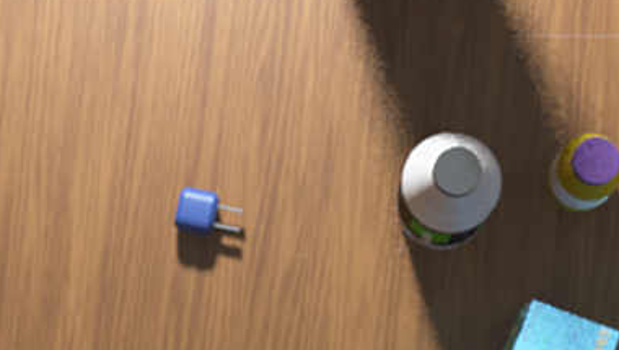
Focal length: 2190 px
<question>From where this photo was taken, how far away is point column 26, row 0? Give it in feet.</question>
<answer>5 feet.</answer>
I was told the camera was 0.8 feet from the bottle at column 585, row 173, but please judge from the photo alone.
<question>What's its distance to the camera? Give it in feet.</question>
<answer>4.6 feet.</answer>
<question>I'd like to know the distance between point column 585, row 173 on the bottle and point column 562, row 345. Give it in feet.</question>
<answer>0.4 feet.</answer>
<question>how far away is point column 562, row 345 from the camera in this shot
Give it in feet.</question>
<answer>4.5 feet.</answer>
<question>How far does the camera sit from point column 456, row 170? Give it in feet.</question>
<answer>4.4 feet.</answer>
